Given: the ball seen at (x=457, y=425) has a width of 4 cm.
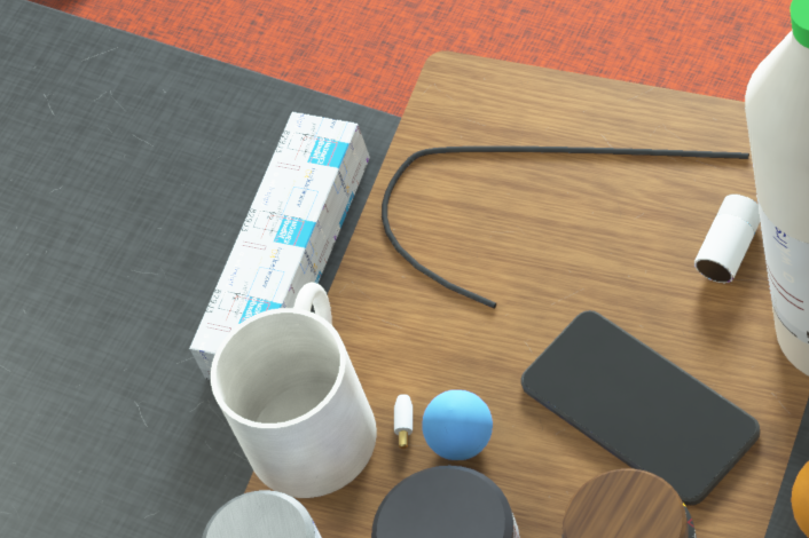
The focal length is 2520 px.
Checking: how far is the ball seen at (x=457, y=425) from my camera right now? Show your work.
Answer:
True size: about 4.0 cm (your figure)
Edges: (432, 400), (482, 450)
Size in pixels = sqrt((482 - 432)^2 + (450 - 400)^2) = 71 px
Depth = focal length * true size / size in pixels = 2520 * 4.0 / 71 = 142.0 cm
